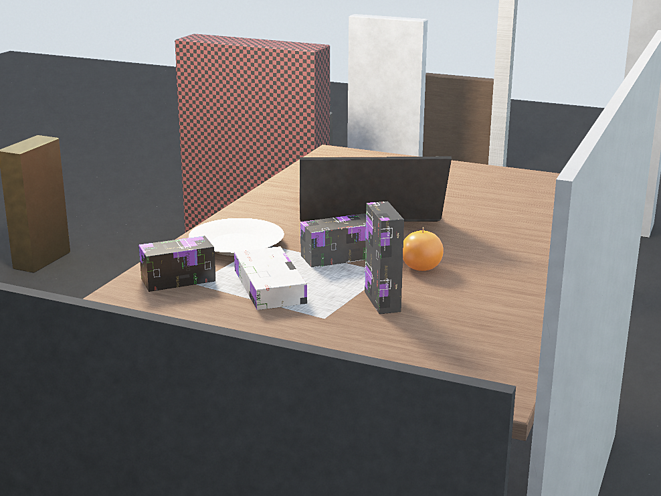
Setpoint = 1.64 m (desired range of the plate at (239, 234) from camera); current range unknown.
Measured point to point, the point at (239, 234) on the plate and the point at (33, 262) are 1.82 m apart.
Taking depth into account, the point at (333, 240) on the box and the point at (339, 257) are 0.04 m apart.
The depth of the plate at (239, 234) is 2.04 m.
